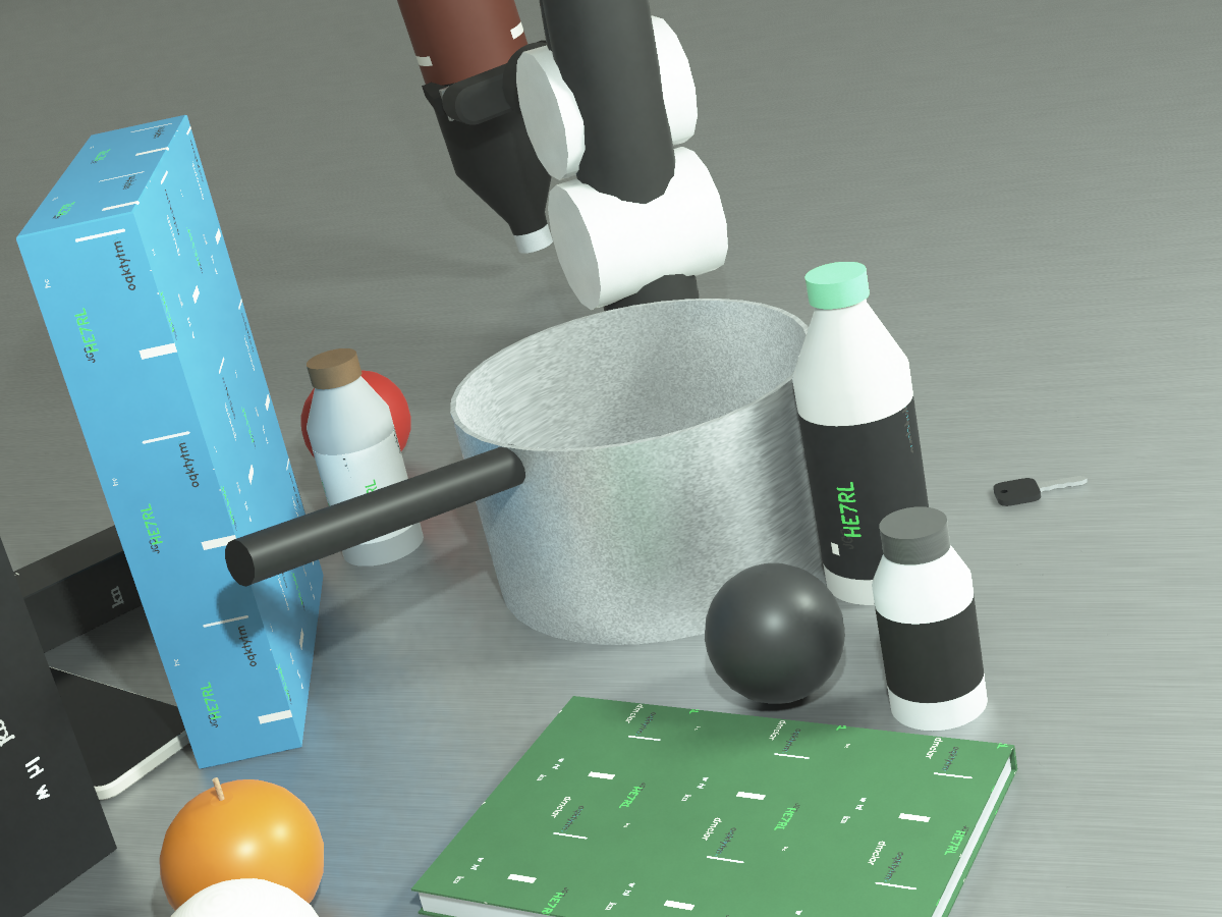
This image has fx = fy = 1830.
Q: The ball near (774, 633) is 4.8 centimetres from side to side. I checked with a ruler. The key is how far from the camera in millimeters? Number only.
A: 750
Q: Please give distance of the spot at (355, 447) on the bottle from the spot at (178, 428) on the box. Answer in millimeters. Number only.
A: 164
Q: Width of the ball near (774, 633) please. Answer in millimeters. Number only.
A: 48
